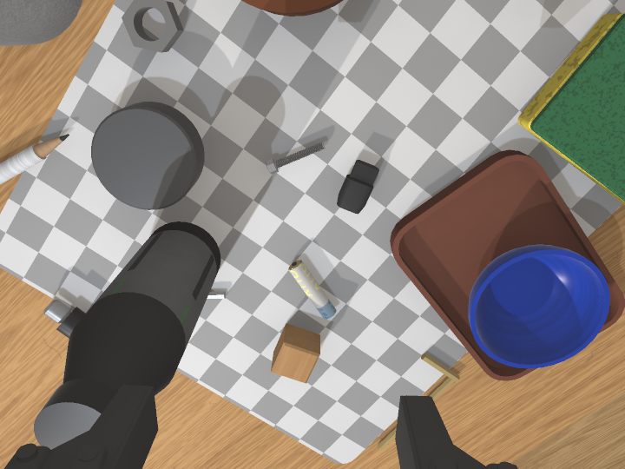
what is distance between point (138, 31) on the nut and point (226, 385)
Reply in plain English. Straight-line distance, point (138, 31) on the nut to point (226, 385): 244 mm.
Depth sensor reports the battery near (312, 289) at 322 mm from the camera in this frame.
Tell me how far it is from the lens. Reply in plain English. The depth at the battery near (312, 289) is 322 mm.
